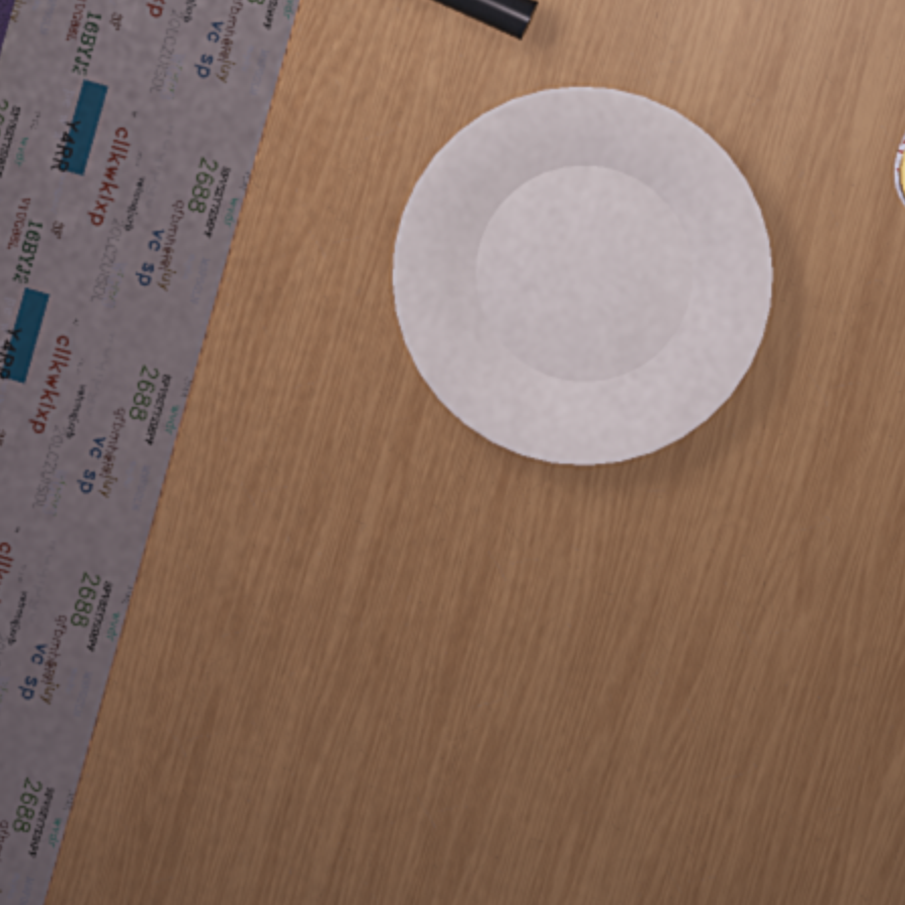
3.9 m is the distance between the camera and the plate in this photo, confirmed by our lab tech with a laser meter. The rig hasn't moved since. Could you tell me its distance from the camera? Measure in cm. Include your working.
Distance ≈ 390.0 cm (given)
There's nothing to calculate: the depth is 390.0 cm.
